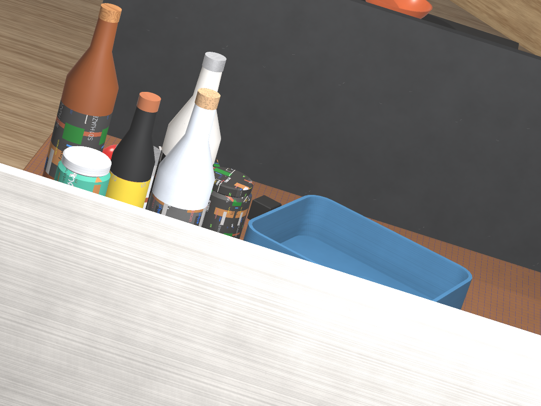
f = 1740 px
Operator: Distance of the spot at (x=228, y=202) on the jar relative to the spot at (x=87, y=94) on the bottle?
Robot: 0.25 m
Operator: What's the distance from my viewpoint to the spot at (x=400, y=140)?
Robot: 2.93 m
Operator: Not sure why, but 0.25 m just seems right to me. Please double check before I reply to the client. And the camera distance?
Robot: 2.93 m
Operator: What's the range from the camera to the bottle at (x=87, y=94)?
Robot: 2.45 m
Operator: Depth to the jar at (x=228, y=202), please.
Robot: 2.51 m
